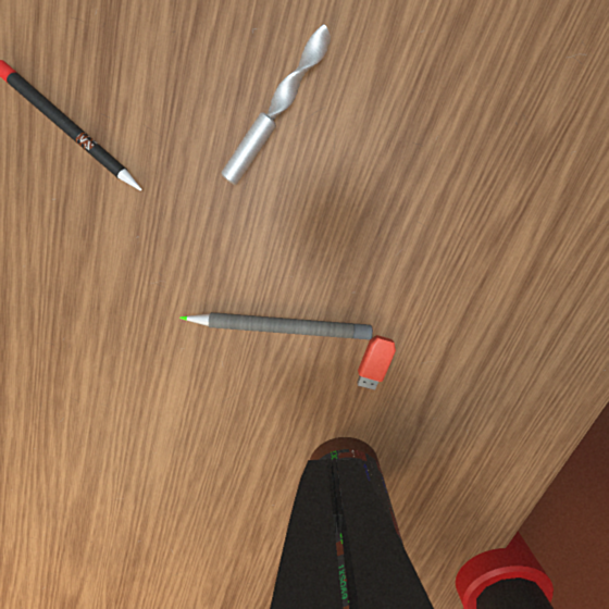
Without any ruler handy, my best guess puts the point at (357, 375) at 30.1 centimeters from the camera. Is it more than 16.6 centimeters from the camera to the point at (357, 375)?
yes
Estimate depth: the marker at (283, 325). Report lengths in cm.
23.7 centimeters
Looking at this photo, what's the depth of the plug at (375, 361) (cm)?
24.7 centimeters
